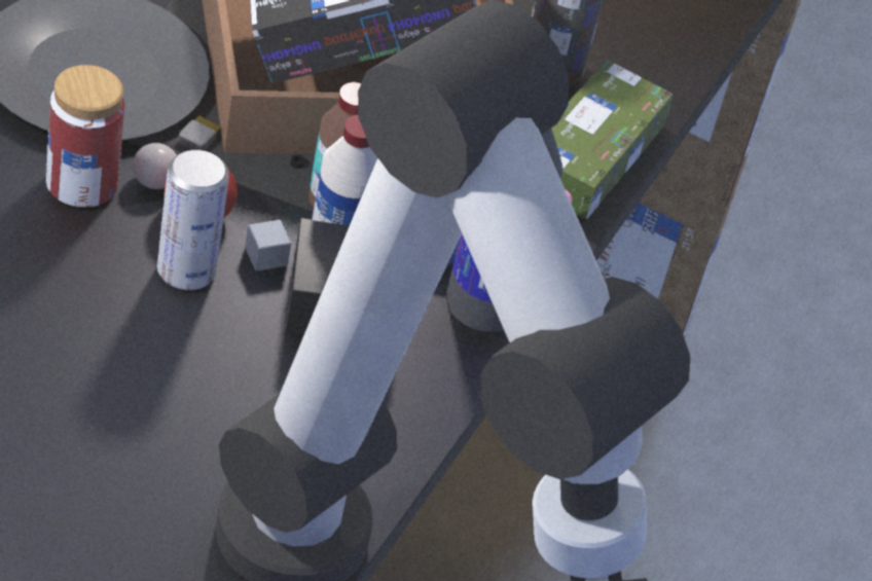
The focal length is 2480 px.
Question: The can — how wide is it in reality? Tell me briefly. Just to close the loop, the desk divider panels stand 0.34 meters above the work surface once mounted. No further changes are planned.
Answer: Measured across, the can comes to 0.05 meters.

